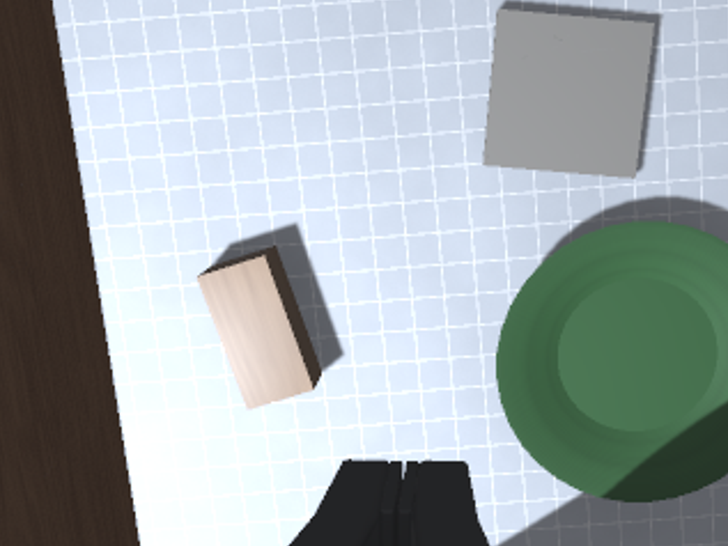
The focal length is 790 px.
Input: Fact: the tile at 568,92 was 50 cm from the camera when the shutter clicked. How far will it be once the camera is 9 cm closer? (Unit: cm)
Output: 41 cm.
